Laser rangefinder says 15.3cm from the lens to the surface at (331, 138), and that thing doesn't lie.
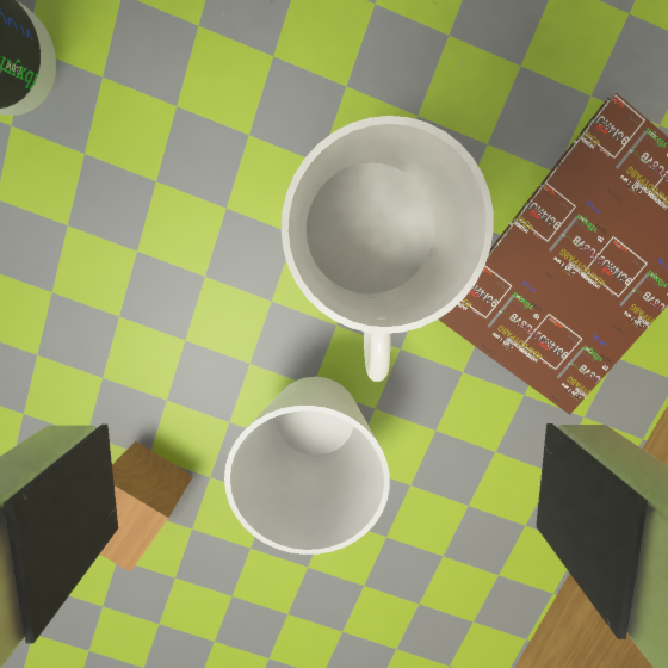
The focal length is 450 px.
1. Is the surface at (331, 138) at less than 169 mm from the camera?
Yes
